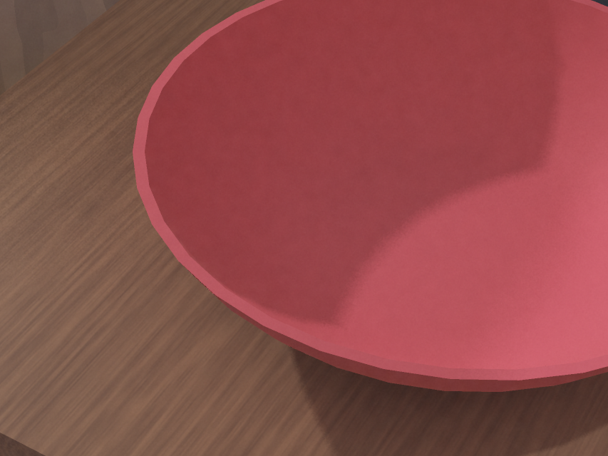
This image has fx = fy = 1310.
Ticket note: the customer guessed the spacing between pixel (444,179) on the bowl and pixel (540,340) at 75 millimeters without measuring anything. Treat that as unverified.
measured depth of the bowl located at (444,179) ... 372 millimeters.
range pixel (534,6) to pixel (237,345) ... 139 millimeters.
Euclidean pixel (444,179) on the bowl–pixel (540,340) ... 65 millimeters.
